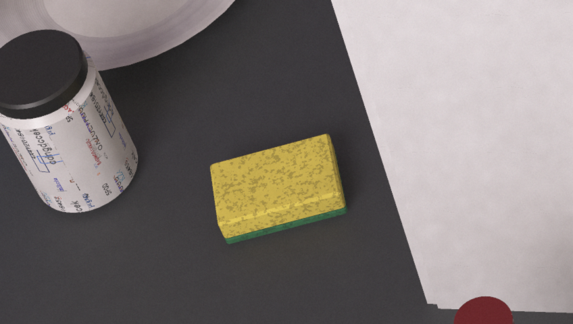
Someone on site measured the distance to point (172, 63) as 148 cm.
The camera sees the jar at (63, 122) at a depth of 131 cm.
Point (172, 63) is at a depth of 148 cm.
